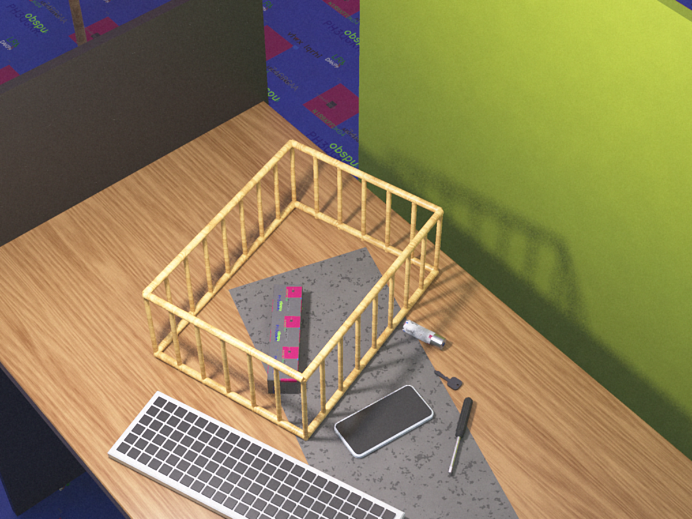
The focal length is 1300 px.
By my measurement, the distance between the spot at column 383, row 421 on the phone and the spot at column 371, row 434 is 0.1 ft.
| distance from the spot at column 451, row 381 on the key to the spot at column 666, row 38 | 2 ft. |
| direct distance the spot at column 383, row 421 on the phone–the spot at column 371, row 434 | 0.1 ft. |
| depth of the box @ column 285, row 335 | 6.7 ft. |
